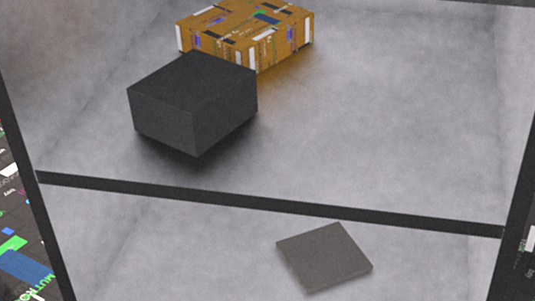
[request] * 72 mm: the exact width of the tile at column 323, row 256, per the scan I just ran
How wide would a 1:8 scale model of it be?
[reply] 9 mm
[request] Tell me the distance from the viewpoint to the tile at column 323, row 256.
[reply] about 666 mm
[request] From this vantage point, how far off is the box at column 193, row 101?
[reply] about 501 mm
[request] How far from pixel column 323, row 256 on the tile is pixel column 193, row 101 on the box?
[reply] about 229 mm
